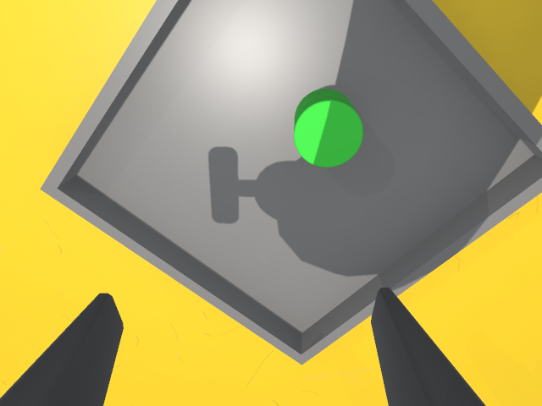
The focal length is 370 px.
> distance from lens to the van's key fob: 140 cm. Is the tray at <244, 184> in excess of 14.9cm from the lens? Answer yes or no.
yes
